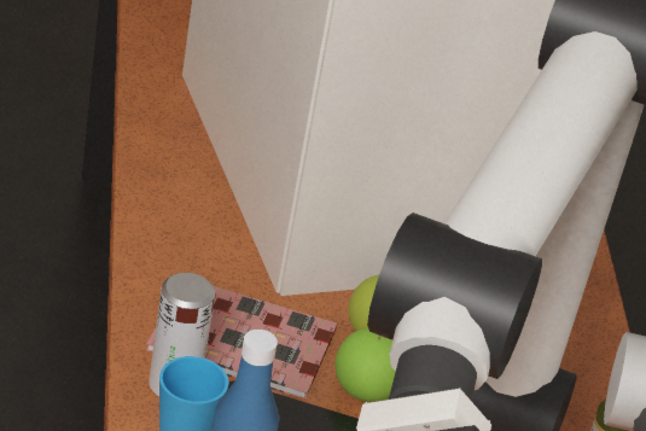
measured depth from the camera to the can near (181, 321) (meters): 2.08
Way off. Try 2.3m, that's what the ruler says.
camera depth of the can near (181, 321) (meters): 2.3
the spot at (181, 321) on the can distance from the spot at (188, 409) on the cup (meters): 0.12
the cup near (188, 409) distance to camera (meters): 2.23
